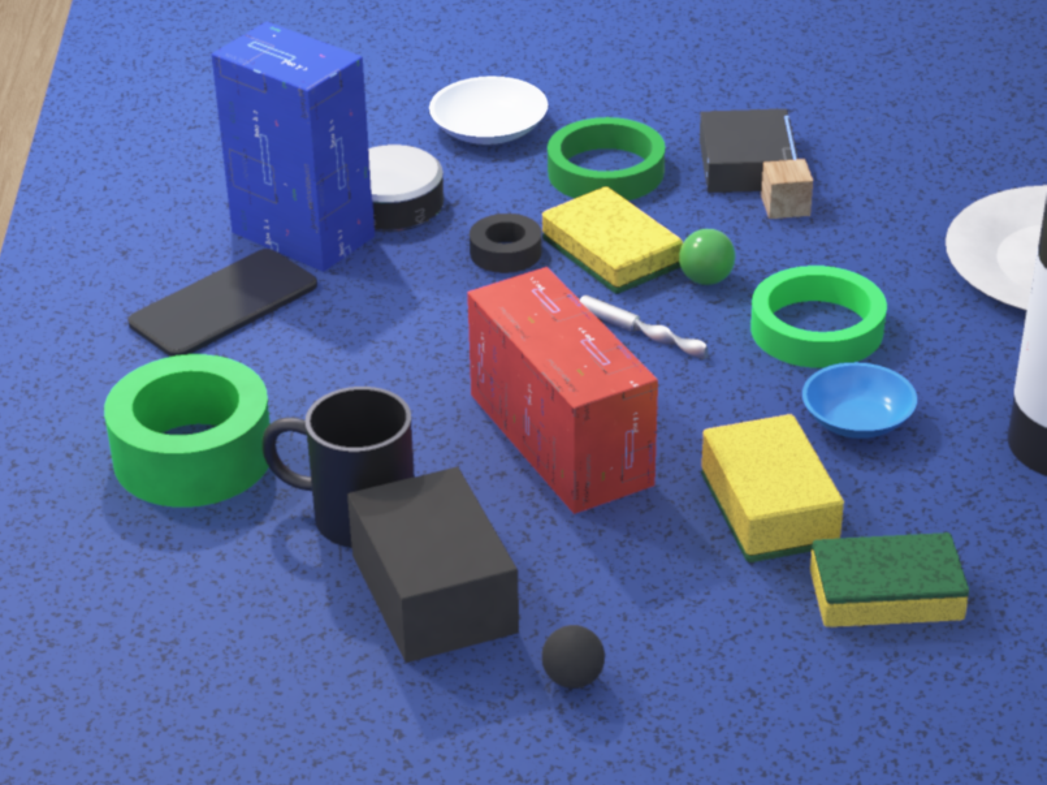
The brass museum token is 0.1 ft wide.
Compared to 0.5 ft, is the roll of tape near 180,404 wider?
No.

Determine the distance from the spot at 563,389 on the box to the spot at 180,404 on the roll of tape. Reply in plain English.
Around 1 ft.

